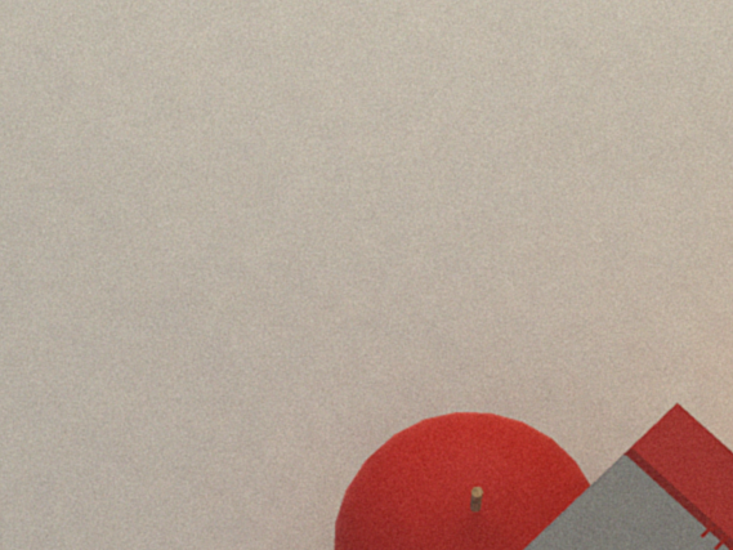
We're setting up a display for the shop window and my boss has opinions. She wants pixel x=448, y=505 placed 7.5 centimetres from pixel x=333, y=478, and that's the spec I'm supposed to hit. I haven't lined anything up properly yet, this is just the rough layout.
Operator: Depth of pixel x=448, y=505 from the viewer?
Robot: Approx. 55.3 centimetres
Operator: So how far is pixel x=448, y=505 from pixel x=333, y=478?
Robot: Approx. 7.2 centimetres
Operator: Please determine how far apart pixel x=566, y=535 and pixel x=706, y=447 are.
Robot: Approx. 2.8 centimetres
